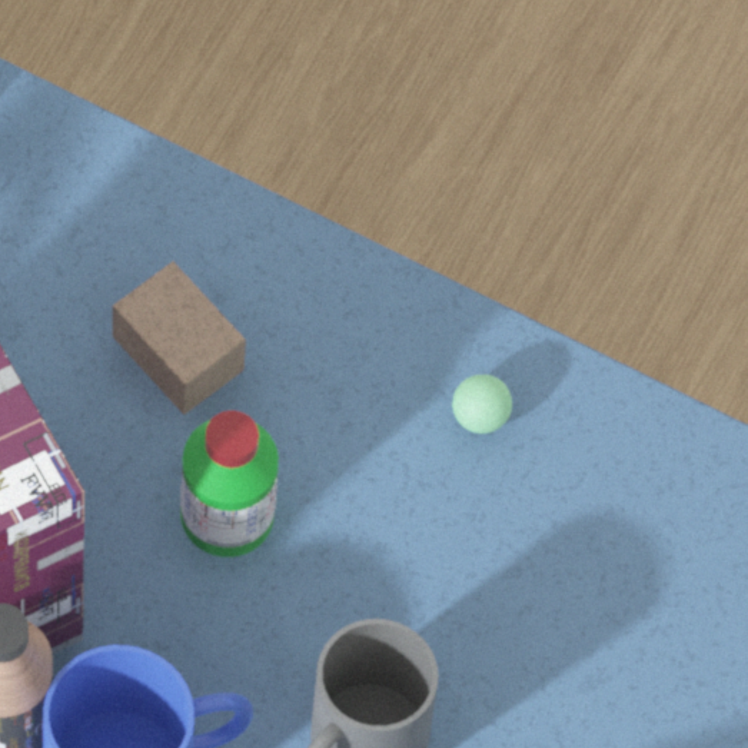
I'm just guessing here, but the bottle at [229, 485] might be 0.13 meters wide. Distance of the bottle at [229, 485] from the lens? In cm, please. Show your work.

Actual span ≈ 5.4 cm
Opposite edges: (182, 482), (277, 486)
Span in the image = sqrt((277 - 182)^2 + (486 - 482)^2) = 95 px
Focal length ≈ 5870 px
Depth = focal length * actual span / span in the image = 5870 * 5.4 / 95 = 333.7 cm
